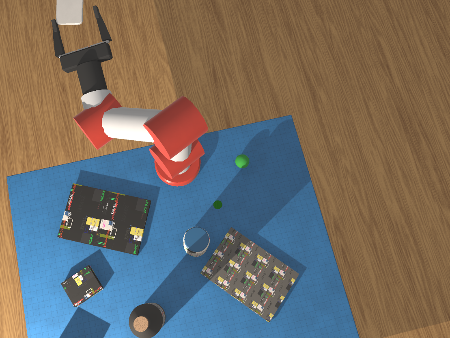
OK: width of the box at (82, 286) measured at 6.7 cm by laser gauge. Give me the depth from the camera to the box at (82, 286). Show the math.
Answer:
Actual span = 6.7 cm (given)
Opposite edges: (67, 295), (96, 276)
Span in pixels = √((96 - 67)² + (295 - 276)²) = 35 px
Focal length ≈ 470 px
Depth = focal length · actual span / span in pixels = 470 · 6.7 / 35 = 90.0 cm
